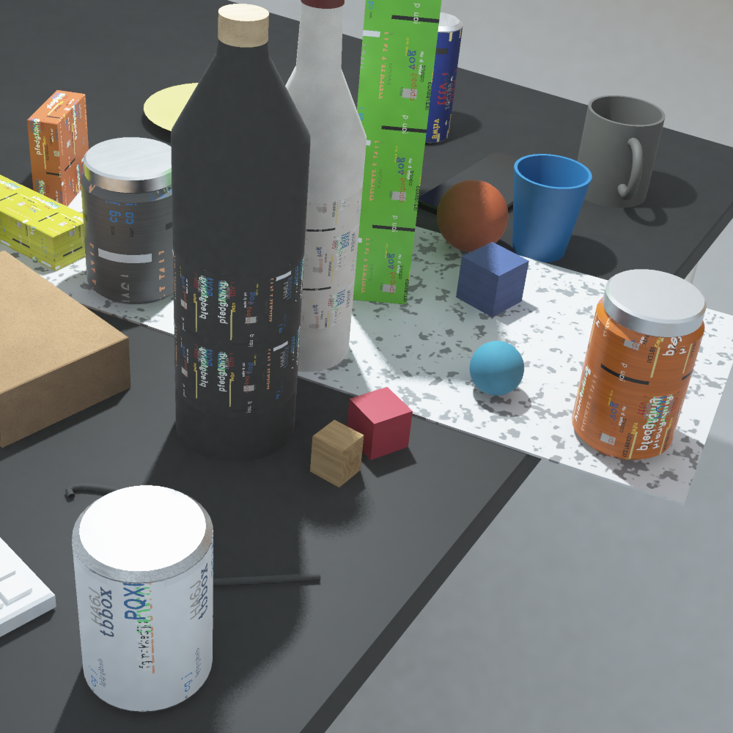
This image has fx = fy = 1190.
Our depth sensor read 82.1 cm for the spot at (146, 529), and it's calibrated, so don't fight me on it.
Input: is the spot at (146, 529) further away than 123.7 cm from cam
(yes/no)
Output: no
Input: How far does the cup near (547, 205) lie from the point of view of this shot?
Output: 140.6 cm
